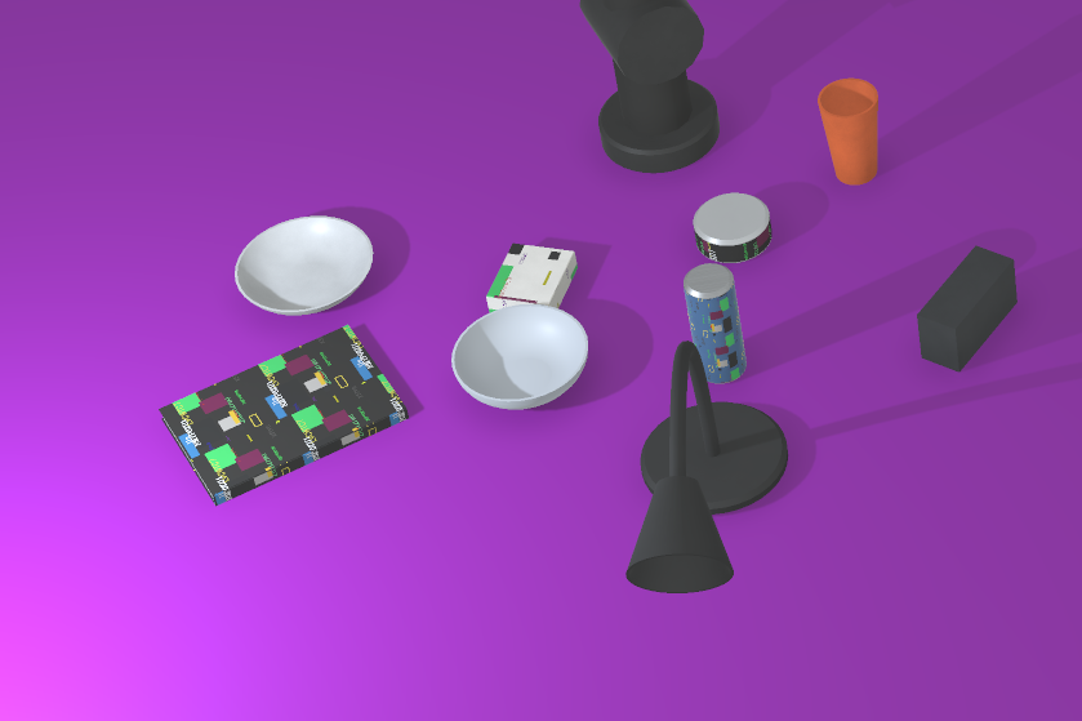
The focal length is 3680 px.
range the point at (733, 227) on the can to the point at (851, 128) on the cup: 0.17 metres
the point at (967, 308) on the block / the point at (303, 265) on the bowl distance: 0.77 metres
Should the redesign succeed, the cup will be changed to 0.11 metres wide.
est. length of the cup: 0.12 metres
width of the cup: 0.06 metres
